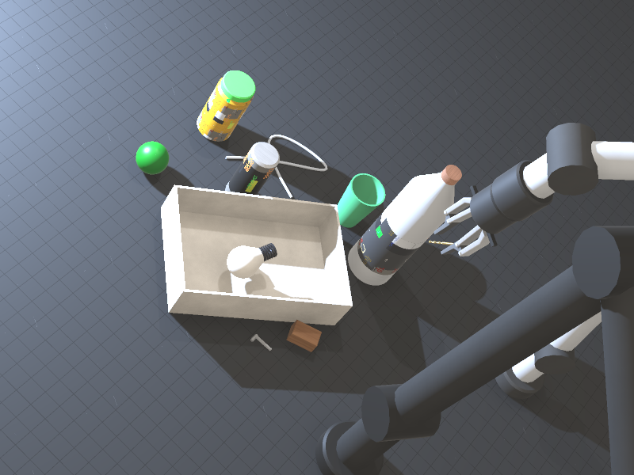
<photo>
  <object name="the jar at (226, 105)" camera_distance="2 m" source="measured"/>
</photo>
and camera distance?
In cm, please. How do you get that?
Distance ~ 200.0 cm (given)
So the depth is 200.0 cm.
